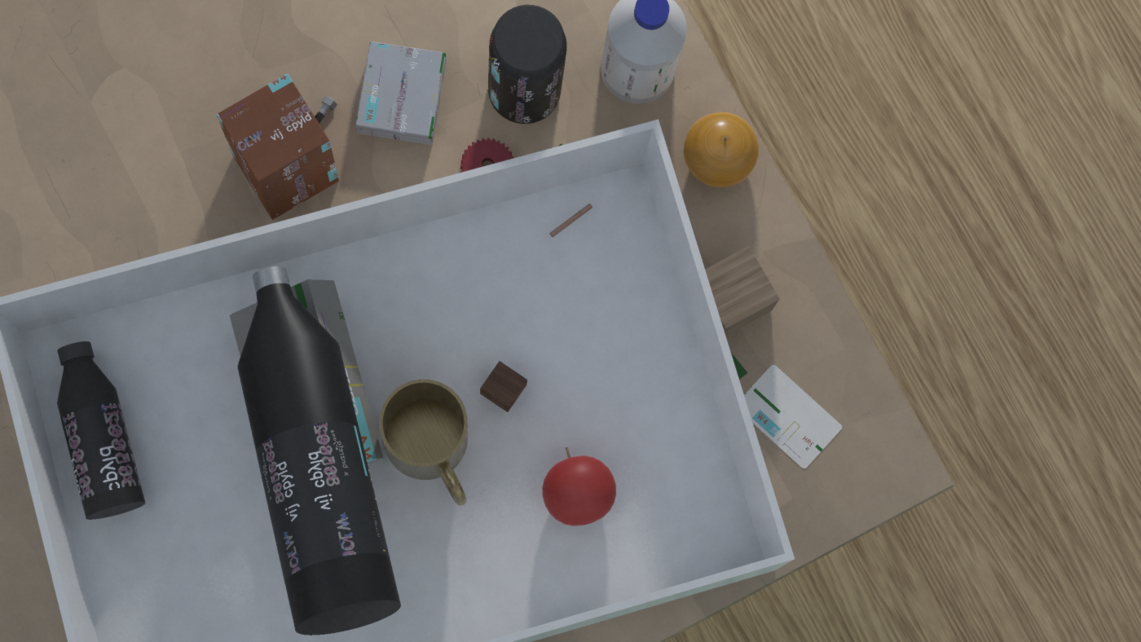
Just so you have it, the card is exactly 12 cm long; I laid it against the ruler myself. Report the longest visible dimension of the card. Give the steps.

Physical span = 12.0 cm (as stated)
So the length is 12.0 cm.
